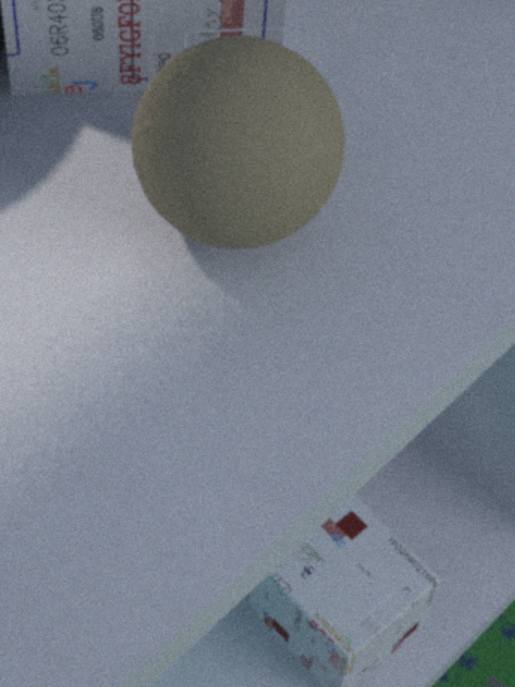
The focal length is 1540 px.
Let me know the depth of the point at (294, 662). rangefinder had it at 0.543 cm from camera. I think there's been a mix-up: it looks like 0.543 m, not 0.543 cm.
